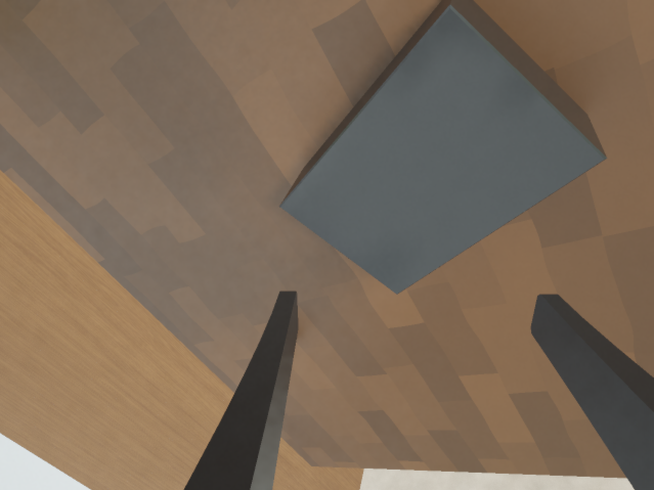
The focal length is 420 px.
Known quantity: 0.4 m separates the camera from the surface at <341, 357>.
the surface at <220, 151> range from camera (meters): 0.28
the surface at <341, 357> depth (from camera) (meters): 0.4
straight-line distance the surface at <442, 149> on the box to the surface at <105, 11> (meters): 0.21
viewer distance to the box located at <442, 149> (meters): 0.19
